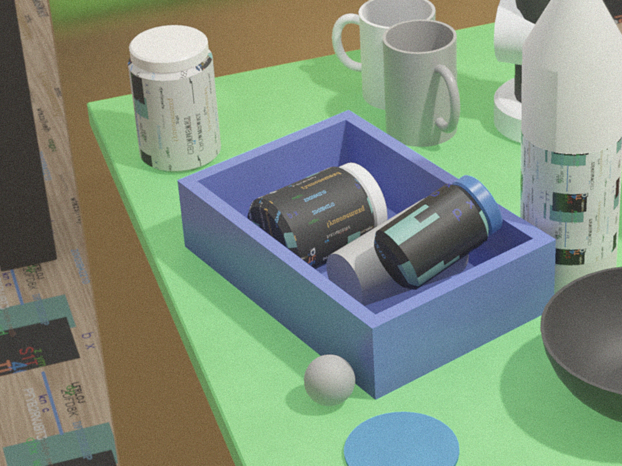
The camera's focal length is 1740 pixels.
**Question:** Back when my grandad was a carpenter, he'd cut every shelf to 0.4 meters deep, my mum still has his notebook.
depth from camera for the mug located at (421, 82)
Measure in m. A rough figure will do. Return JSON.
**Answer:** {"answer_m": 1.8}

